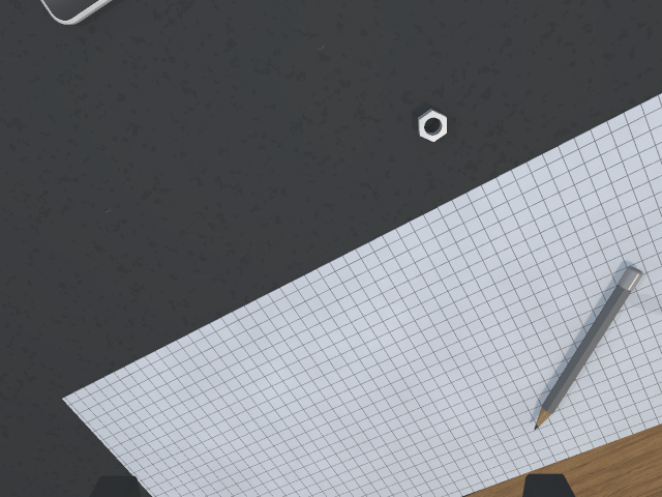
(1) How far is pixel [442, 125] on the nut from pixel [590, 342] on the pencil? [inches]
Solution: 7.3 in.
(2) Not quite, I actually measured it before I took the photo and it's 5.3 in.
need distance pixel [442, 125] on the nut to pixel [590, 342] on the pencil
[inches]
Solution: 5.3 in.
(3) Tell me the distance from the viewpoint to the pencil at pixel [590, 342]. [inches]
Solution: 10.5 in.
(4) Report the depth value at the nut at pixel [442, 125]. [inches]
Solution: 9 in.
